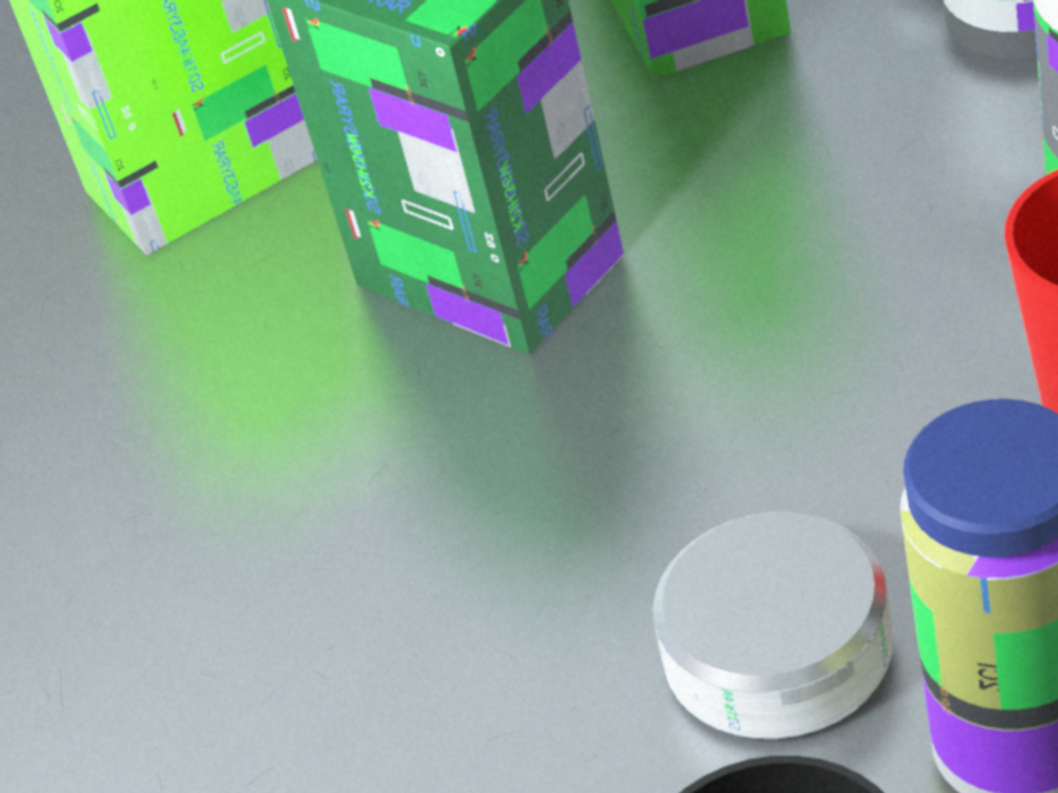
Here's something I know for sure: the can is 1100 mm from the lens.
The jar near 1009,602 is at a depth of 970 mm.
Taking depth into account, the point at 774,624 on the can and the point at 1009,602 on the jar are 151 mm apart.
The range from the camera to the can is 1100 mm.
